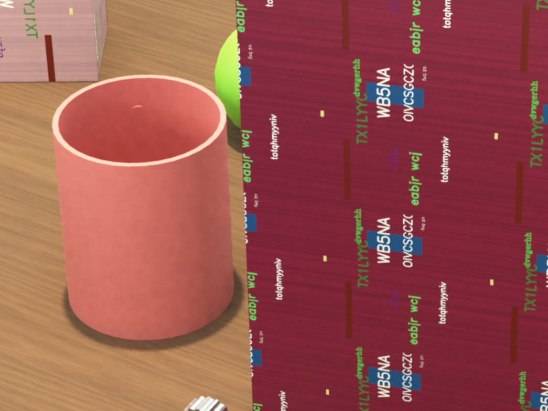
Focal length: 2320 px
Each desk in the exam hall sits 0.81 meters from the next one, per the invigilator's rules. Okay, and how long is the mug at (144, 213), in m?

Roughly 0.14 meters at its longest.

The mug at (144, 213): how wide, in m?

I'd say 0.09 meters.

